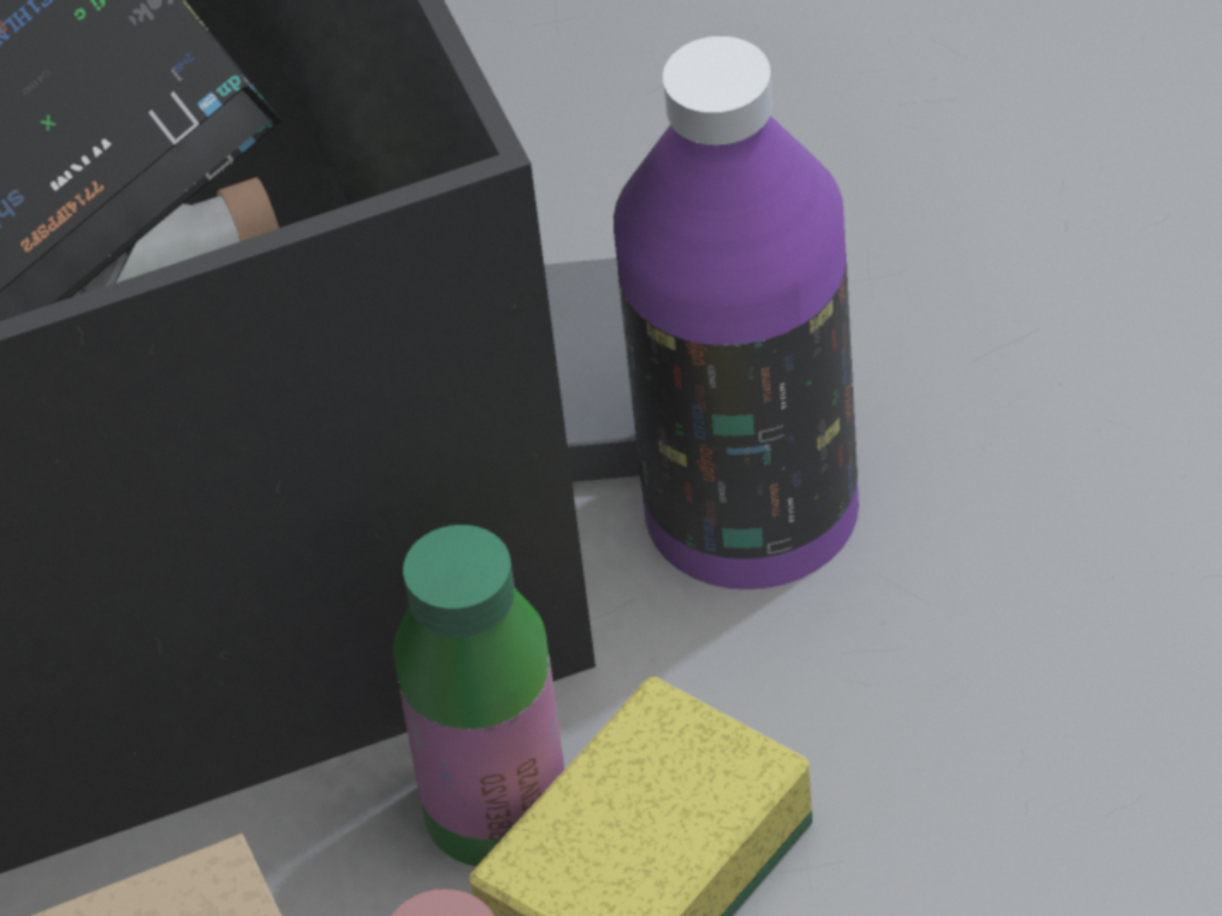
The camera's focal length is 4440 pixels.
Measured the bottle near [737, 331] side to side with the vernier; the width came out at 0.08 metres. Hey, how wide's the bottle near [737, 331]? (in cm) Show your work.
Actual size ~ 8.0 cm (as stated)
Answer: 8.0 cm
